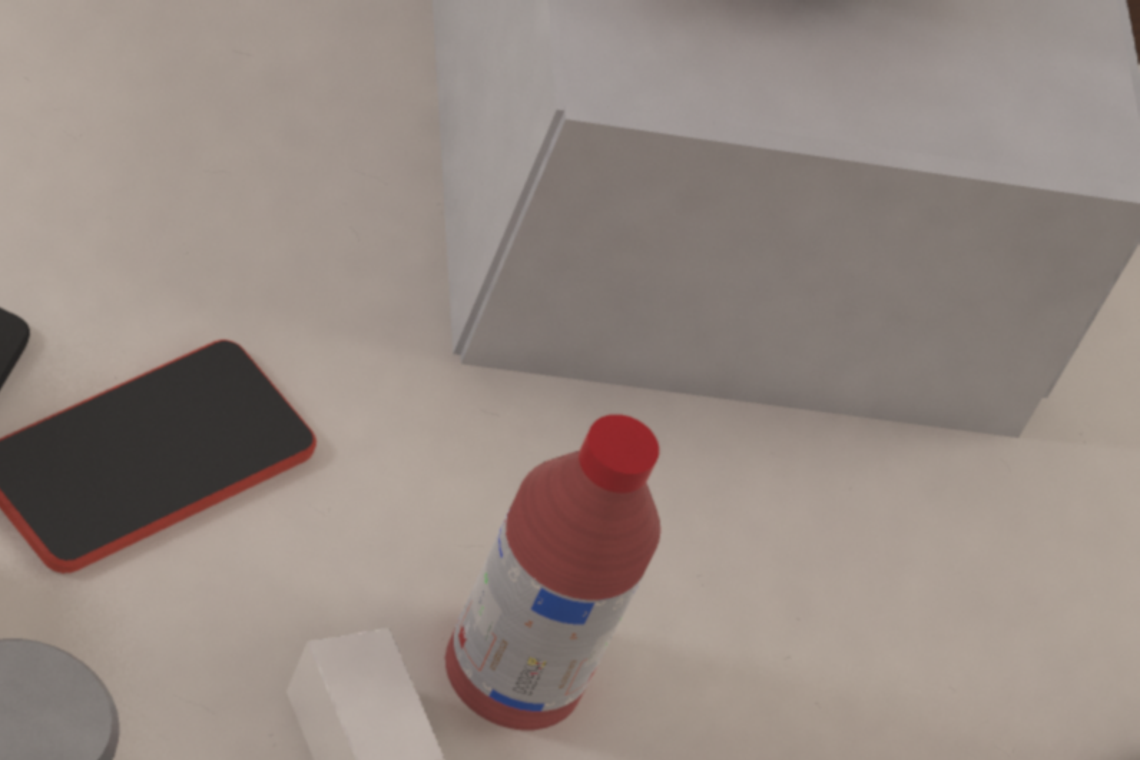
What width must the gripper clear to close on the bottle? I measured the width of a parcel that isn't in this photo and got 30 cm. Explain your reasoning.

Distance ~ 184.2 cm
Edges: (496, 539), (629, 601)
Apparent size = sqrt((629 - 496)**2 + (601 - 539)**2) = 147 px
Focal length ~ 4500 px
Actual size = distance * apparent size / focal length = 184.2 * 147 / 4500 = 6.0 cm
